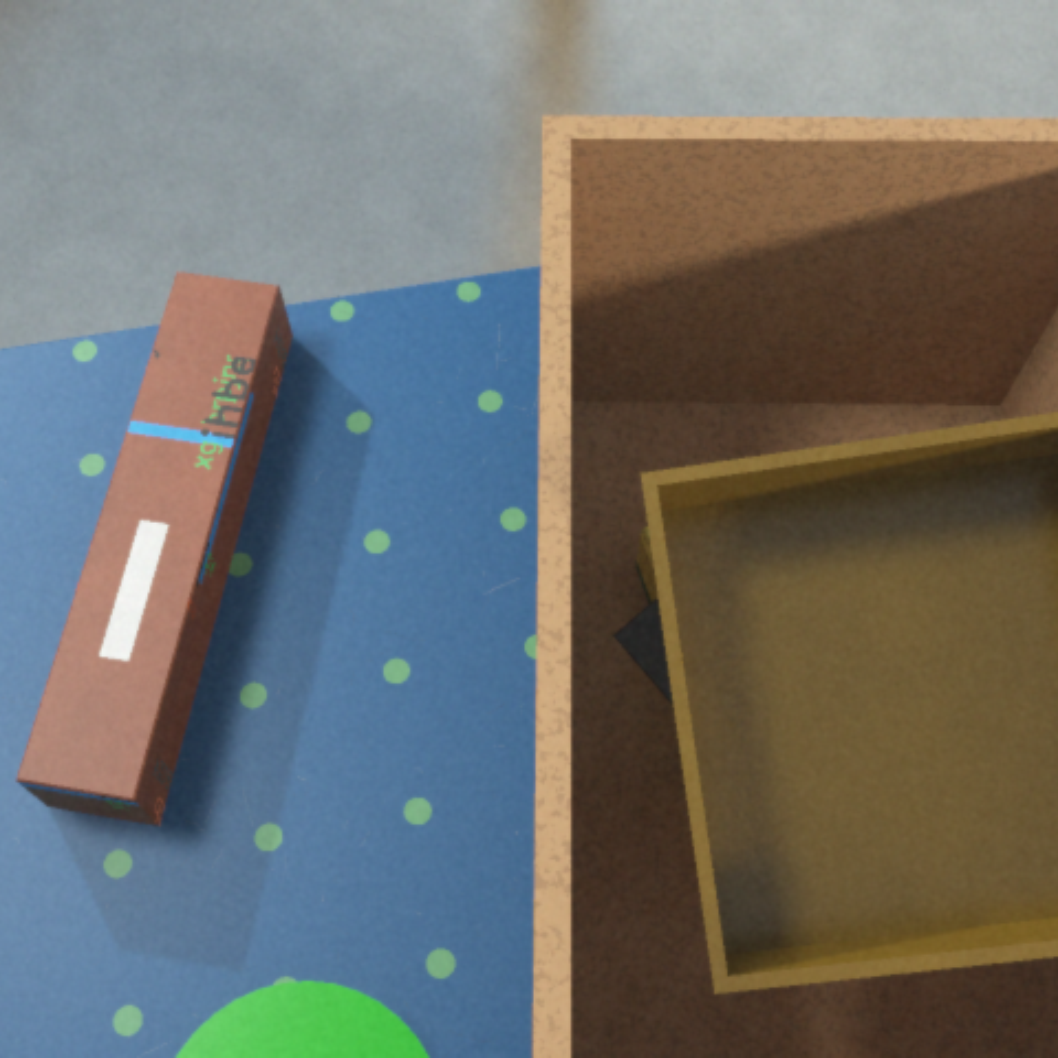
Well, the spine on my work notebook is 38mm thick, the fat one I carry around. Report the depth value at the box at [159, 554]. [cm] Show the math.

Physical span ≈ 5.2 cm
Opposite edges: (98, 528), (230, 564)
Span in the image = √((230 - 98)² + (564 - 528)²) = 137 px
Focal length ≈ 1470 px
Depth = focal length × physical span / span in the image = 1470 × 5.2 / 137 = 55.8 cm
